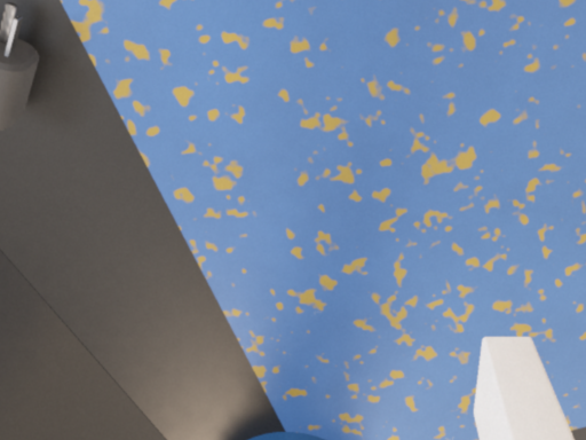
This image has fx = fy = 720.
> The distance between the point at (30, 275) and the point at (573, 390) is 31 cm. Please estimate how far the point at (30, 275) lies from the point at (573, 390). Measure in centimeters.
31 cm
